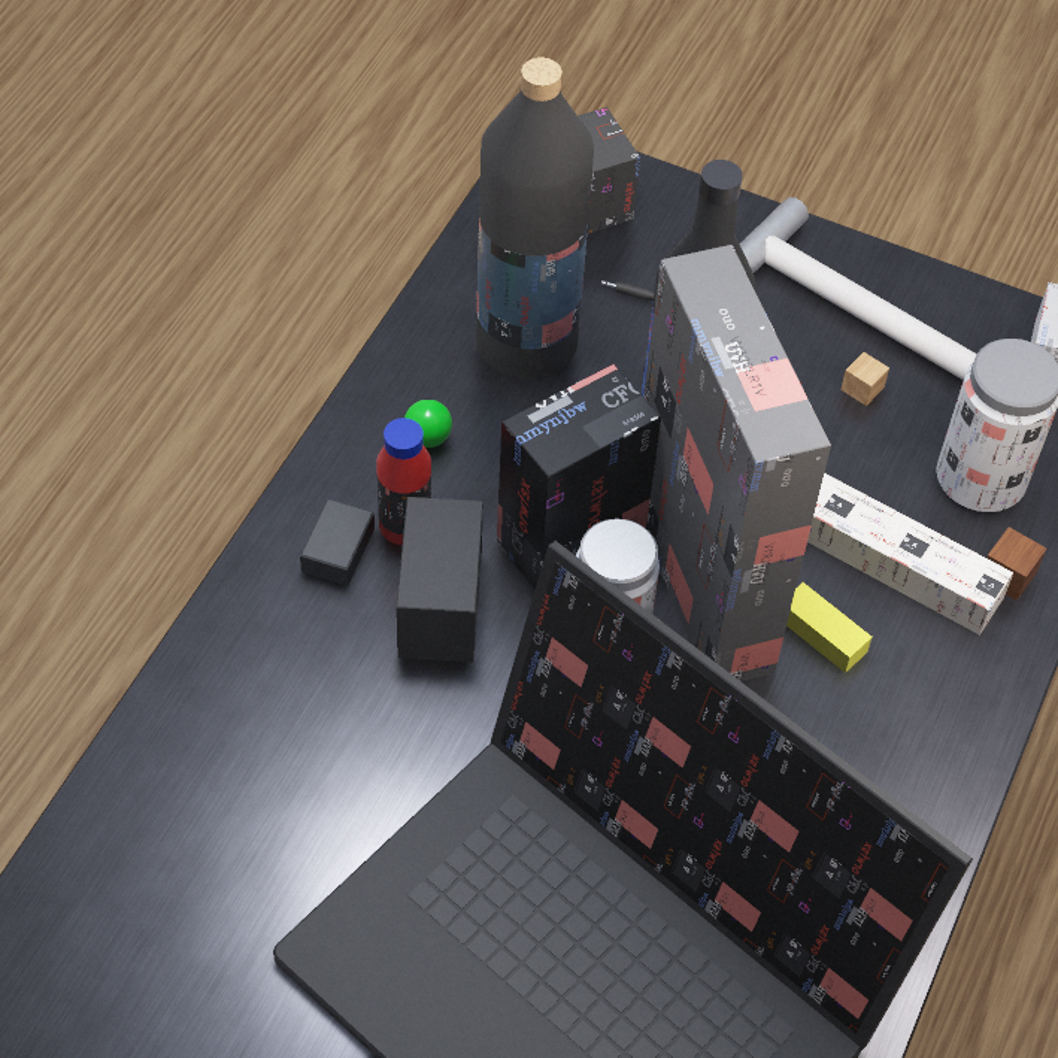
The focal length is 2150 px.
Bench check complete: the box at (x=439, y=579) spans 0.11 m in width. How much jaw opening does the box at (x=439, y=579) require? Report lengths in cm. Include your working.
Real size: about 11.0 cm (as stated)
So the width is 11.0 cm.
